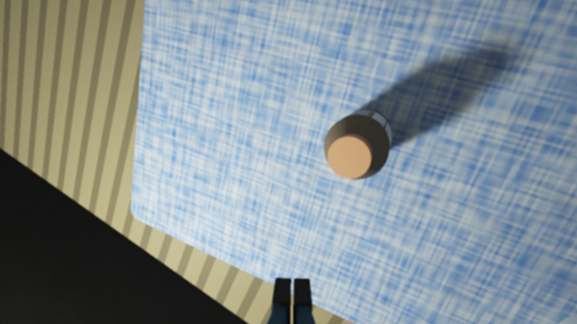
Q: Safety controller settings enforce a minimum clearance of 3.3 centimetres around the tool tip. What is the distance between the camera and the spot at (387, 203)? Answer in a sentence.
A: The range from the camera to the spot at (387, 203) is 31.3 centimetres.
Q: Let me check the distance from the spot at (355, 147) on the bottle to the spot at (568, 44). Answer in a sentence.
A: A string stretched from the spot at (355, 147) on the bottle to the spot at (568, 44) would measure 20.1 centimetres.
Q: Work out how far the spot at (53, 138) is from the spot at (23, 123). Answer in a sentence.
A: Between the spot at (53, 138) and the spot at (23, 123), the distance is 7.1 centimetres.
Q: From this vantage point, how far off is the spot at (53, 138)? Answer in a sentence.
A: Seen from the camera, the spot at (53, 138) lies at a depth of 47.9 centimetres.
